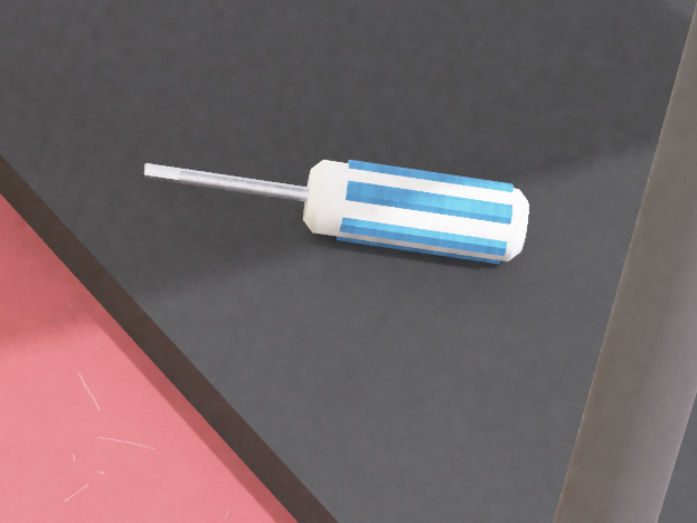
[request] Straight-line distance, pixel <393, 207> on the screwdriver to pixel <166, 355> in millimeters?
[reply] 79
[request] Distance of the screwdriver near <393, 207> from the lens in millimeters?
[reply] 841
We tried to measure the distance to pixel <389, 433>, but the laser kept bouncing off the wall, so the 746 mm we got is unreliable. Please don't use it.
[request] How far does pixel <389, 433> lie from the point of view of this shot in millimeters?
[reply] 791
